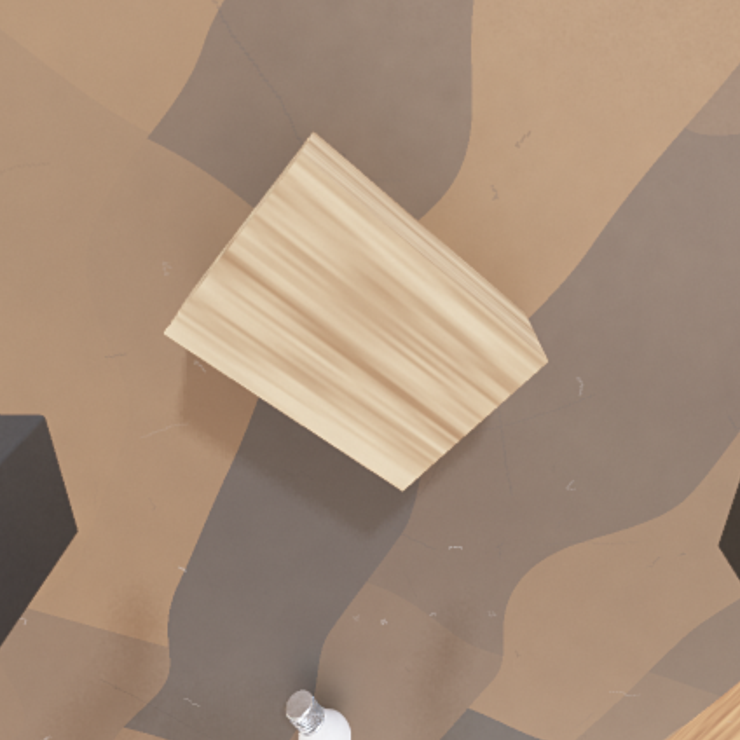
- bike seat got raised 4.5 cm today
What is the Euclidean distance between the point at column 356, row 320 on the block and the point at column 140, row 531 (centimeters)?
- ~12.3 cm
